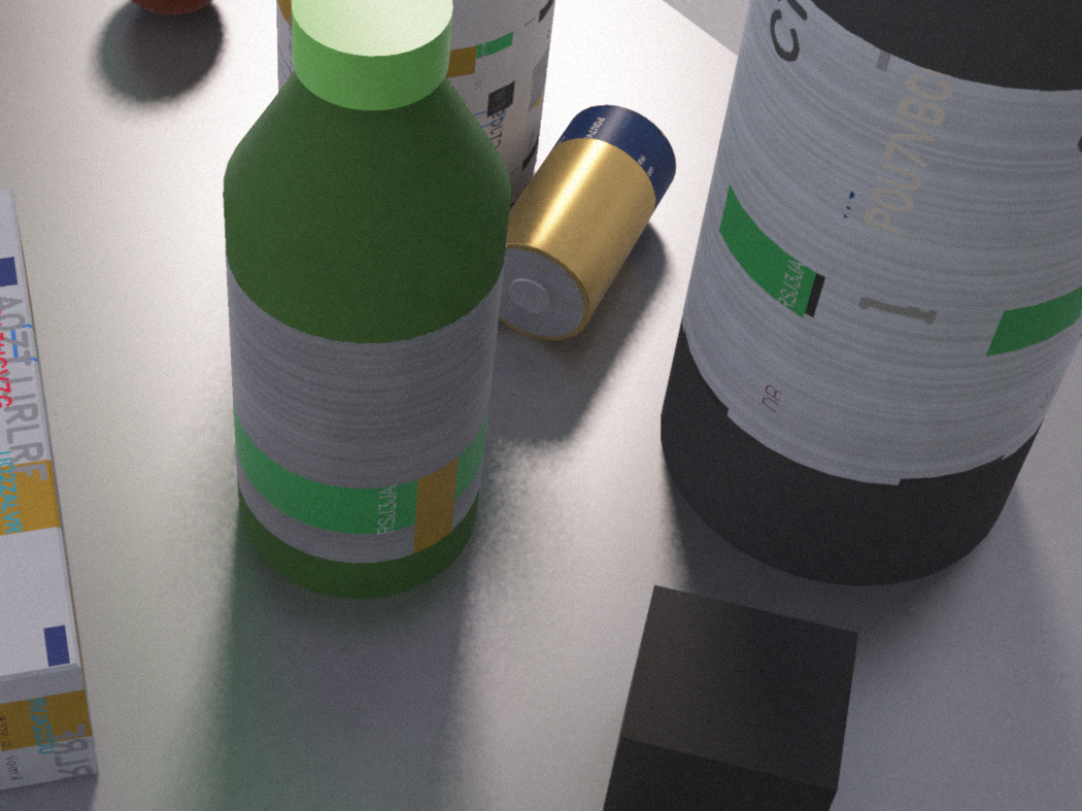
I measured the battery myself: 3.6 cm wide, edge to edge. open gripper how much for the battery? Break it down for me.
Physical size ≈ 3.6 cm (your figure)
Answer: 3.6 cm
